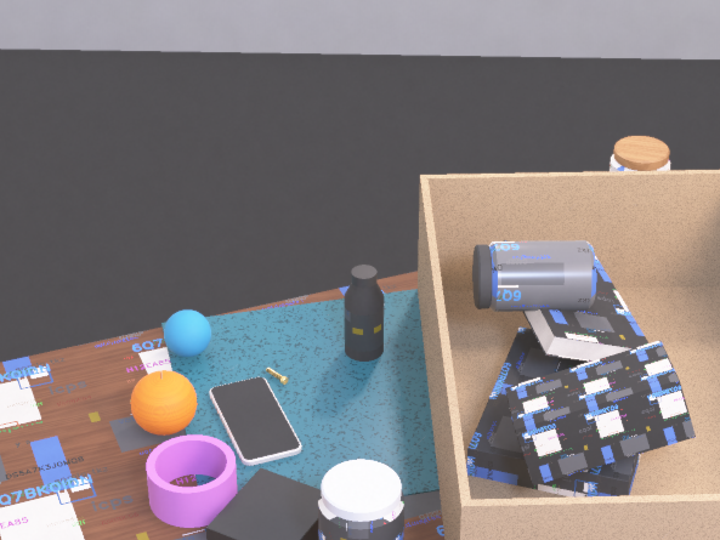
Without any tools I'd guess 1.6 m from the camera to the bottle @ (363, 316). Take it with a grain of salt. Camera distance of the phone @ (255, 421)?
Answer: 1.81 m
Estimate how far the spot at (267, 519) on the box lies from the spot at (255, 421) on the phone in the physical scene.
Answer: 0.19 m
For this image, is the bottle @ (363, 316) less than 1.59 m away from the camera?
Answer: No
